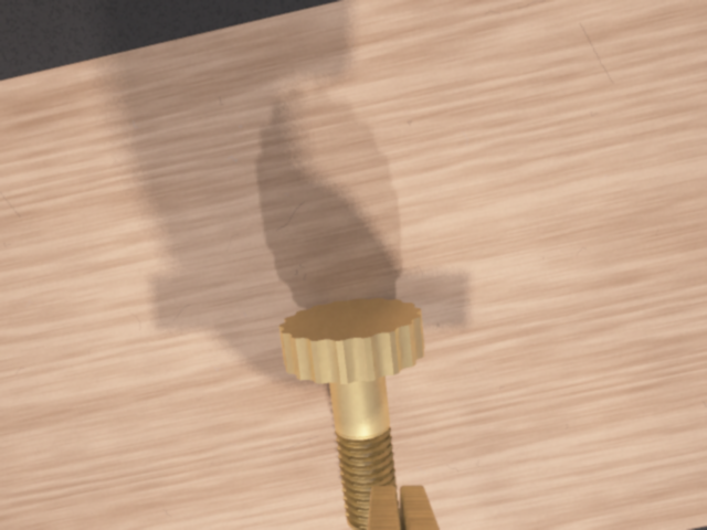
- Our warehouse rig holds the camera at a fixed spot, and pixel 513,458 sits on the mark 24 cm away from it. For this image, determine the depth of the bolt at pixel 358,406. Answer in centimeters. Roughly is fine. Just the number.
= 20
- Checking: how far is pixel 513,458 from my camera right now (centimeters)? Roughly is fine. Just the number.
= 24
